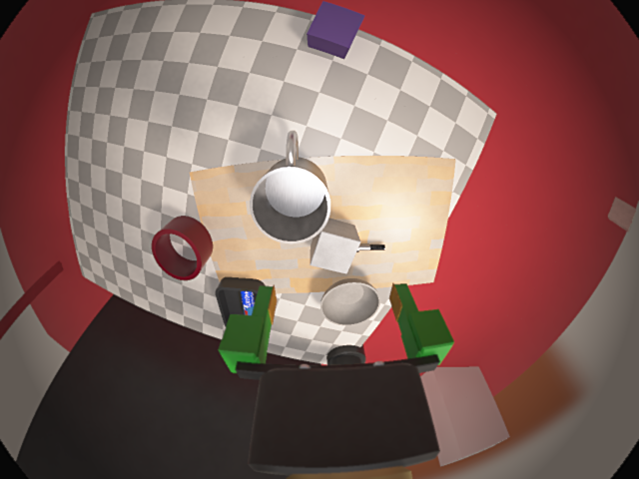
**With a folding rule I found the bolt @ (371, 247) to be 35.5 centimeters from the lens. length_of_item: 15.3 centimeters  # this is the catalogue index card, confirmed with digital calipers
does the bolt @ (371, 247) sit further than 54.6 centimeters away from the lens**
No

